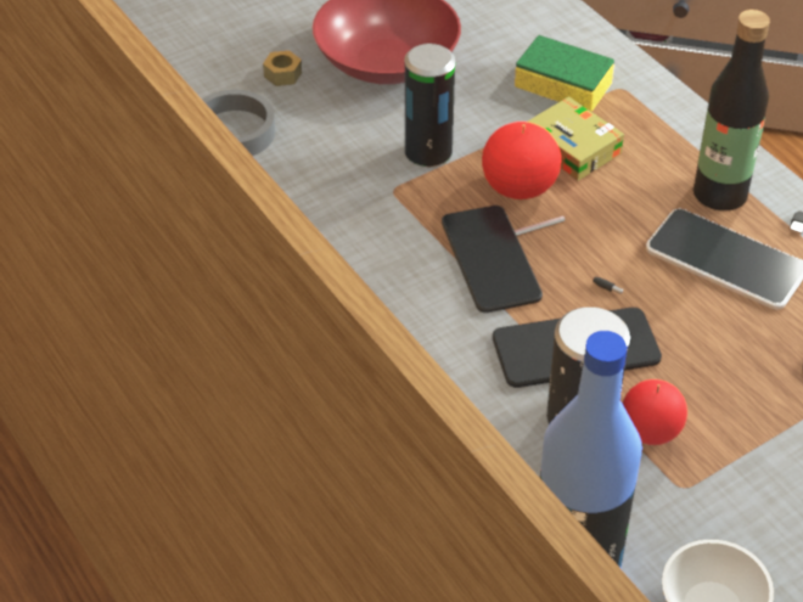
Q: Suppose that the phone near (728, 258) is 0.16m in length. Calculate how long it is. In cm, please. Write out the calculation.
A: Physical span = 16.0 cm (your figure)
Answer: 16.0 cm
